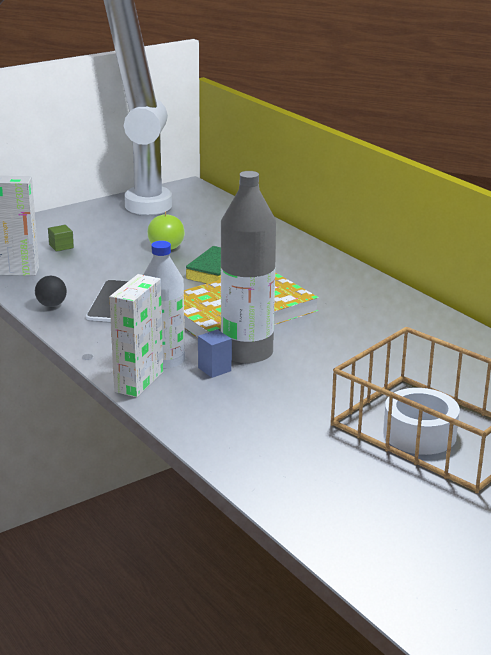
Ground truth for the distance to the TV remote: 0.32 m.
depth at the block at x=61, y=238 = 2.25 m
